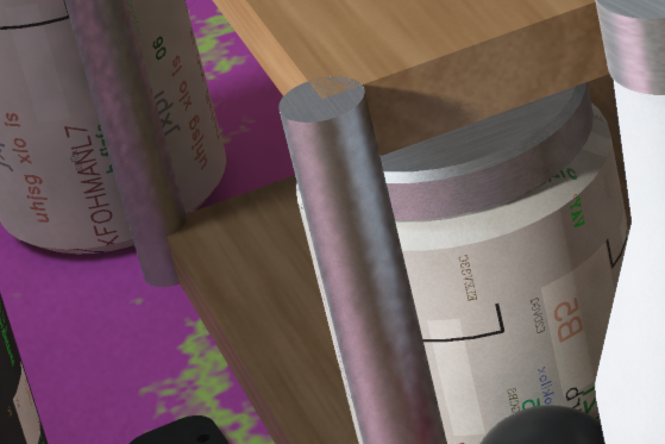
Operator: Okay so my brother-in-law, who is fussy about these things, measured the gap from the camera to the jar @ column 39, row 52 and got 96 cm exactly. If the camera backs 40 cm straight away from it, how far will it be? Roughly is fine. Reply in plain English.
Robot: It works out to 136 cm.
